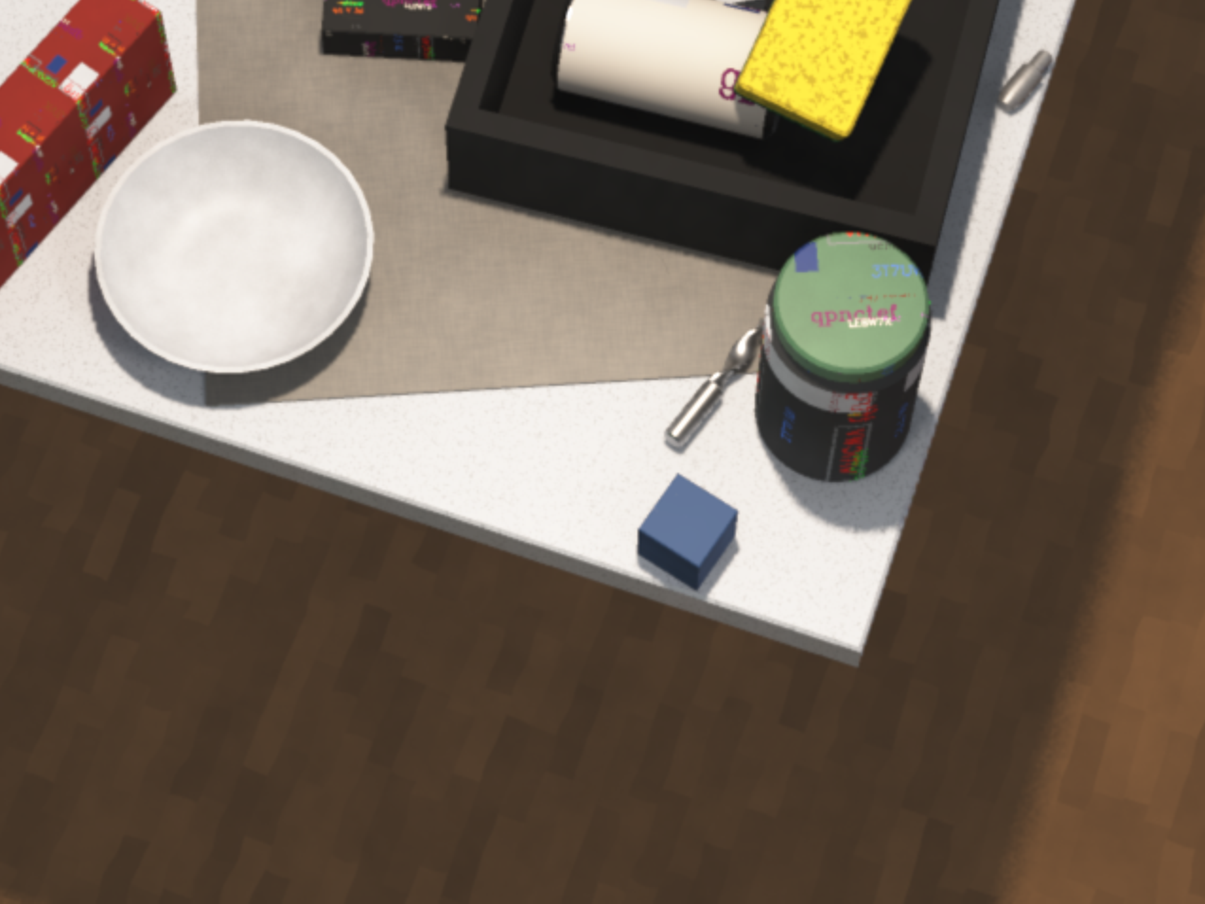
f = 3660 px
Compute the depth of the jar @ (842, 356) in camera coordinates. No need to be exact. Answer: It's about 176 centimetres away.
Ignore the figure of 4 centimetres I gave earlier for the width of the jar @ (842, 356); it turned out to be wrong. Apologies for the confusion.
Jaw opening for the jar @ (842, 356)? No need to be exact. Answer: Just about 8 centimetres.
